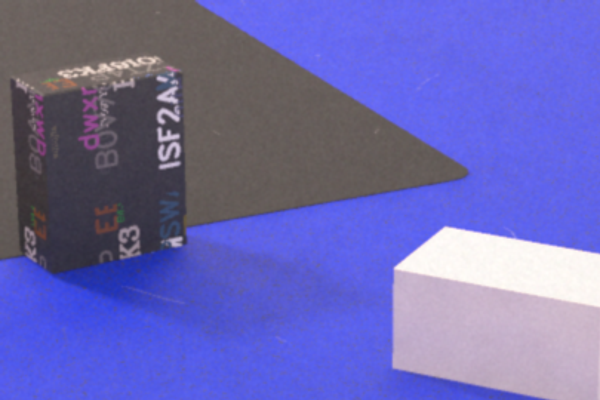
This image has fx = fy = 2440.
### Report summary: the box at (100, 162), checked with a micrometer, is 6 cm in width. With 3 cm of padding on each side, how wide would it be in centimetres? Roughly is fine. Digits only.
12

